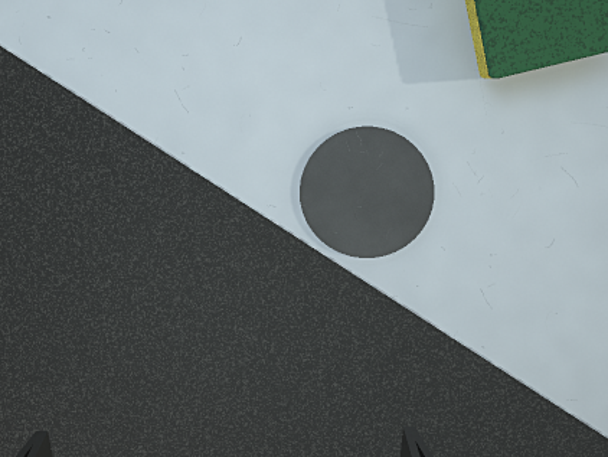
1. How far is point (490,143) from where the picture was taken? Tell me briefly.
Roughly 391 mm from the viewpoint.
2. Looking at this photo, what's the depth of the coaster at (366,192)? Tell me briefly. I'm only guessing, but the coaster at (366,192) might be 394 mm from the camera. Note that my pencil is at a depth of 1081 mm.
Maybe 400 mm.
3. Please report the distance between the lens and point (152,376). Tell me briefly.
About 1469 mm.
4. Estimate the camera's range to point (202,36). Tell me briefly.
Close to 387 mm.
